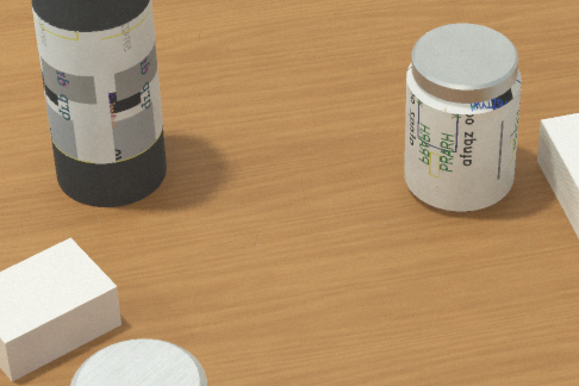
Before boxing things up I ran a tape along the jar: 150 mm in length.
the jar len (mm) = 150
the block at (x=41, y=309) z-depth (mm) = 1338
